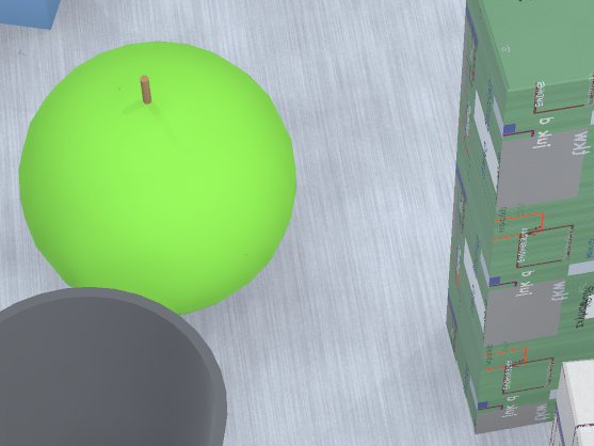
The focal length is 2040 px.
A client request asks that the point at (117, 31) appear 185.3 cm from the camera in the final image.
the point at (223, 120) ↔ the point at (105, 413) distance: 9.1 cm
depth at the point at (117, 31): 70.5 cm
